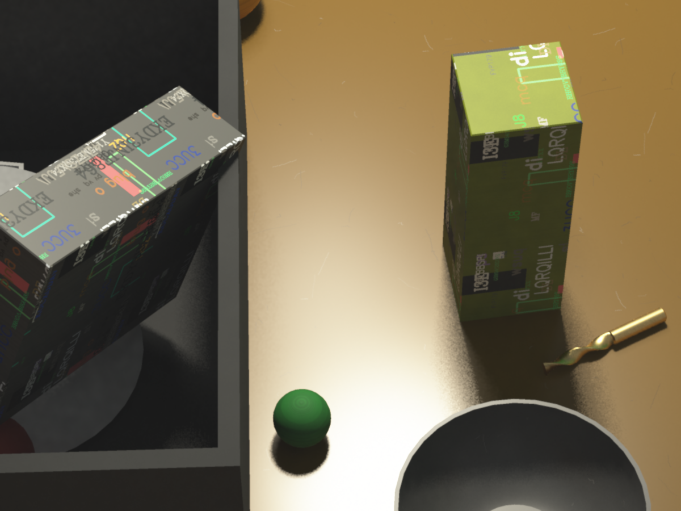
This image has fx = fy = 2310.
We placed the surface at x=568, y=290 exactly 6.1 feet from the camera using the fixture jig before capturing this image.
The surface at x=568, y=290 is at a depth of 6.1 feet.
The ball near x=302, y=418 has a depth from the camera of 5.7 feet.
